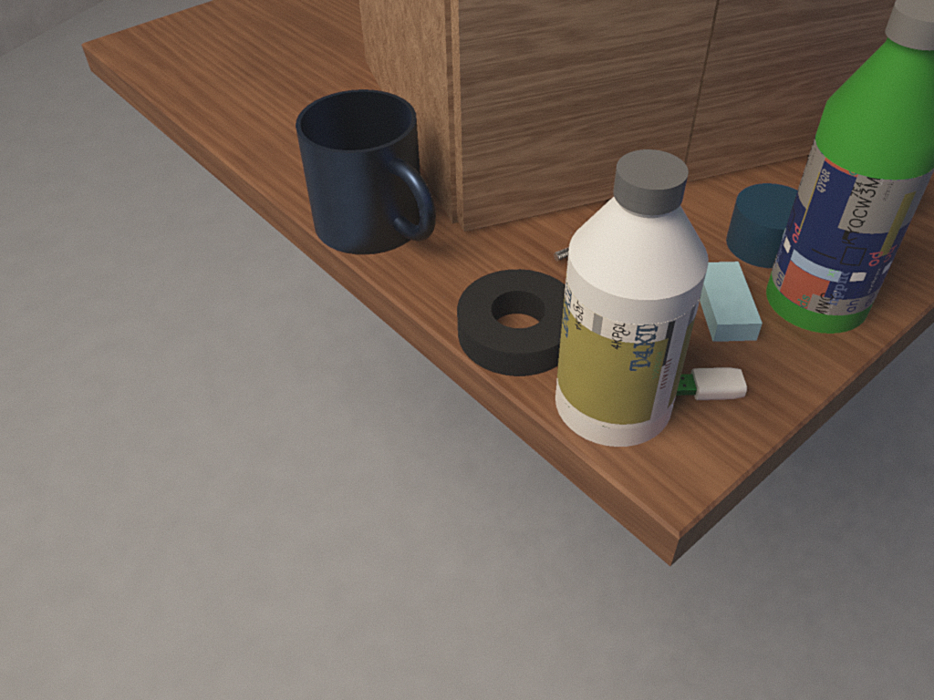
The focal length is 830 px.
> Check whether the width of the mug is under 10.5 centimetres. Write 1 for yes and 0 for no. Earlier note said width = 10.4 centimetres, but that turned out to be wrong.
1.
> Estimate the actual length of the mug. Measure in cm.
Roughly 10.8 centimetres.
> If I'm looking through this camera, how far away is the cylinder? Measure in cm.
Roughly 51.9 centimetres.
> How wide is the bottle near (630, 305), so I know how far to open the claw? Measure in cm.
Roughly 6.1 centimetres.
